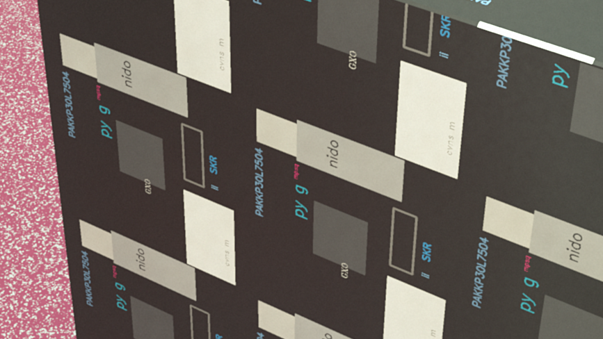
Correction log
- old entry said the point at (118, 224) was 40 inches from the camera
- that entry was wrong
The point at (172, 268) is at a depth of 19.2 inches.
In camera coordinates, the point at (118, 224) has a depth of 19.4 inches.
